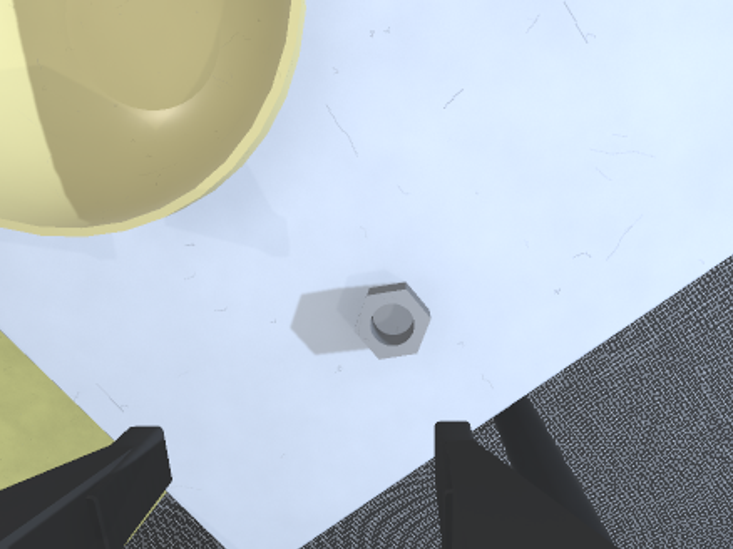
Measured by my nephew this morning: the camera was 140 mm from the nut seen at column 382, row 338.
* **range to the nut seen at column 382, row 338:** 140 mm
